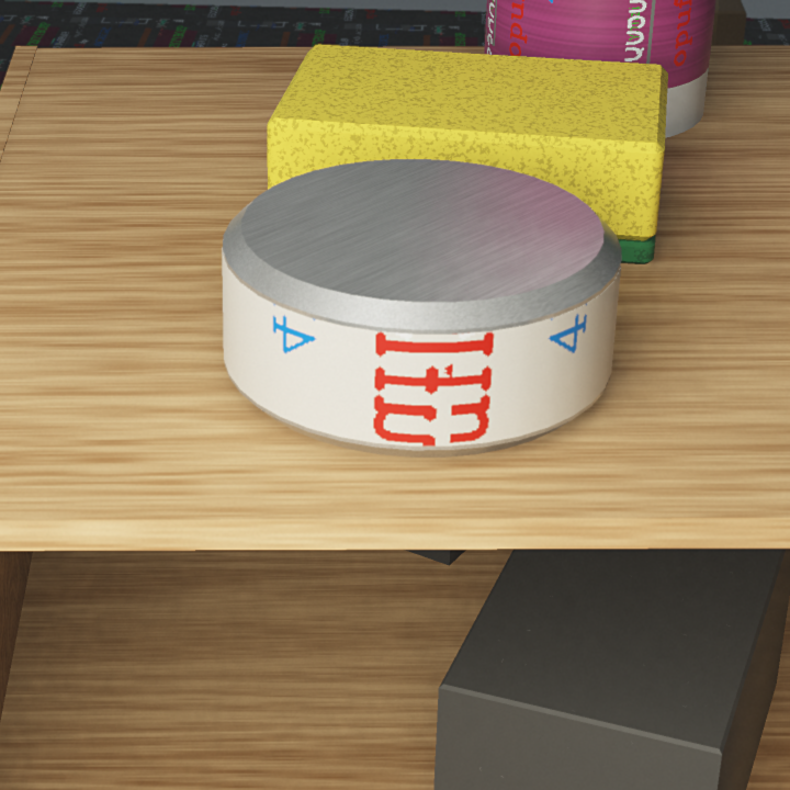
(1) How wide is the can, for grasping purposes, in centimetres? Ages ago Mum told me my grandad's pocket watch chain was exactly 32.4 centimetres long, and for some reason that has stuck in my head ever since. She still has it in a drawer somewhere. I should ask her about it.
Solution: 8.2
